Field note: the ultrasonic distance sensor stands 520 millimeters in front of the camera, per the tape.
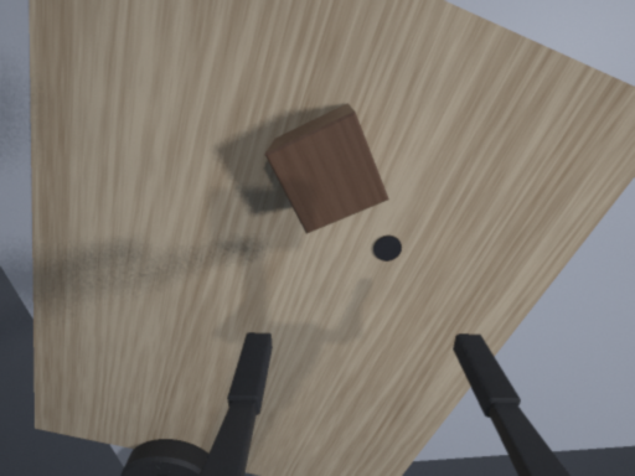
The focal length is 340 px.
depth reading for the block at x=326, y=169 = 166 millimeters
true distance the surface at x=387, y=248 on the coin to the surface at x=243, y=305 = 117 millimeters
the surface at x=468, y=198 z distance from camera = 222 millimeters
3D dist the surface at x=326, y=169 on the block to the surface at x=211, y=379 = 225 millimeters
